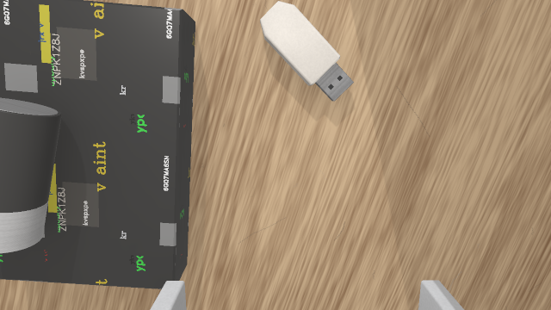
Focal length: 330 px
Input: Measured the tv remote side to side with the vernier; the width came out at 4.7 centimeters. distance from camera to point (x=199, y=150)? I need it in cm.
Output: 15.6
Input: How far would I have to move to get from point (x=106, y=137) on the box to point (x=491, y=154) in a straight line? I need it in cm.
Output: 17.3
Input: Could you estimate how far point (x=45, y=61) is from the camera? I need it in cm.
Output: 12.5
